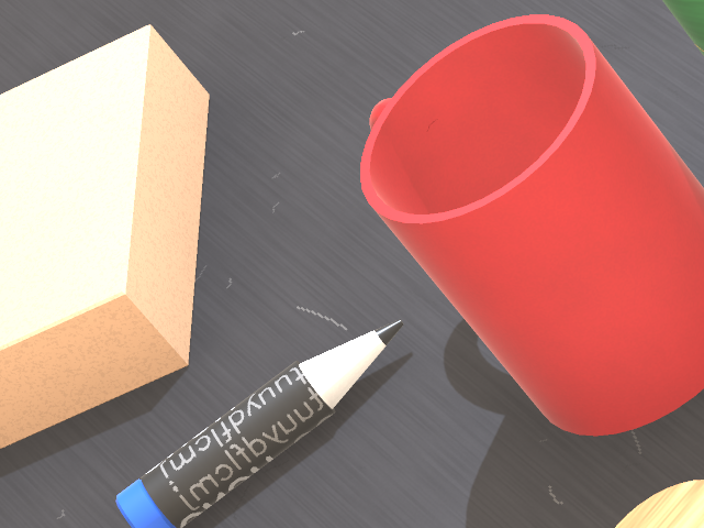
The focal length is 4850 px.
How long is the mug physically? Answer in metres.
0.11 m
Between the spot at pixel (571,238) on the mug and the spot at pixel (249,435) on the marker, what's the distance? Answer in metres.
0.15 m
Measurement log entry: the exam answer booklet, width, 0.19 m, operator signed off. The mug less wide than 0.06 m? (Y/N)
N
